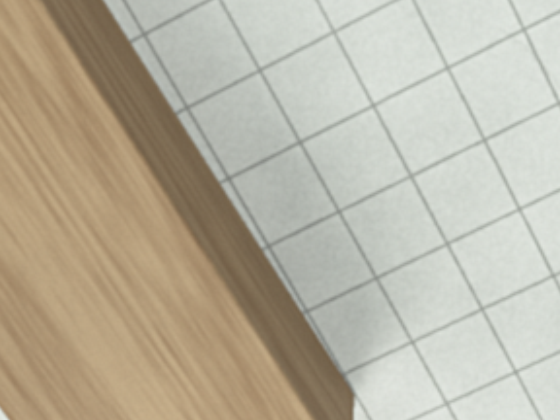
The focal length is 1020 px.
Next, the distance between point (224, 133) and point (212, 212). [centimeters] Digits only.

1.5

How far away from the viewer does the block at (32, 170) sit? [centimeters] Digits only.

14

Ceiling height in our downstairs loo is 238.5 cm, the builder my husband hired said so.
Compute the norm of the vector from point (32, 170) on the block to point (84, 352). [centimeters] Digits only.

2.7

